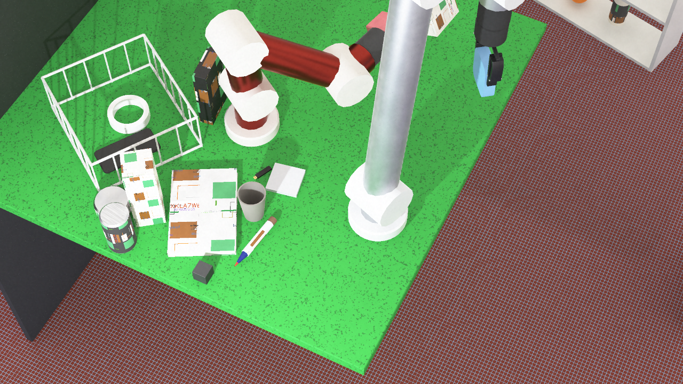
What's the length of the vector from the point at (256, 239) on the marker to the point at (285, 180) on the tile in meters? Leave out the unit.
0.2
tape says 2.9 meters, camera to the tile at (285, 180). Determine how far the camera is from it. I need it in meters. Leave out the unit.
2.9
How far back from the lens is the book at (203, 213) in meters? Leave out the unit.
2.8
